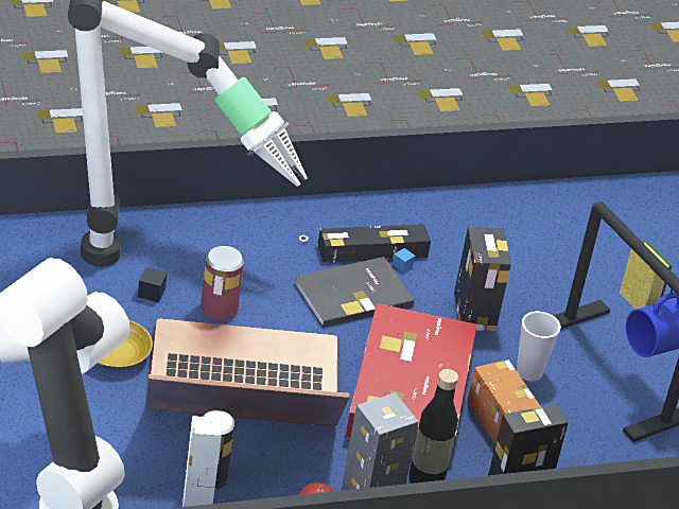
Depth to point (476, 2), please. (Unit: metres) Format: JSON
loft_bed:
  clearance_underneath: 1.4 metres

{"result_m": 6}

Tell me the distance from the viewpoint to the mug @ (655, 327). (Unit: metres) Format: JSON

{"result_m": 3.65}

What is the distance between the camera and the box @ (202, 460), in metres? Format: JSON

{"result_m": 3.38}

